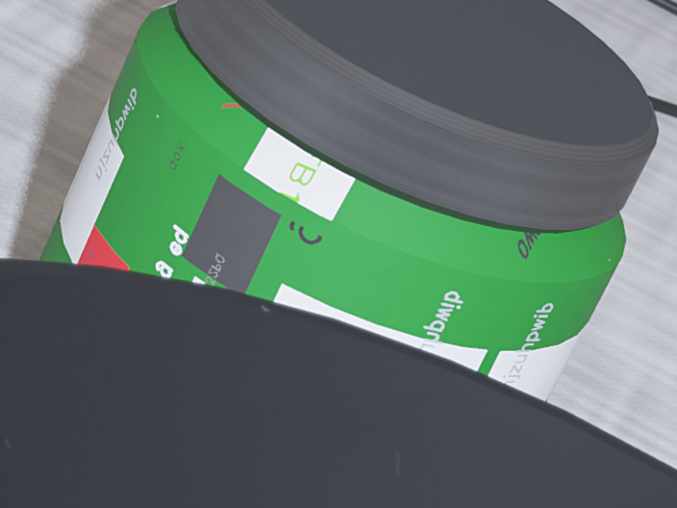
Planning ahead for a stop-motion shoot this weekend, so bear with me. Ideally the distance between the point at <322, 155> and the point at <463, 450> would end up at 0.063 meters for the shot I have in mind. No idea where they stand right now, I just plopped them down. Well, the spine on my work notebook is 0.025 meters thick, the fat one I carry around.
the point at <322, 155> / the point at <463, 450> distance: 0.081 meters
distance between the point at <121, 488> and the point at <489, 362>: 0.101 meters
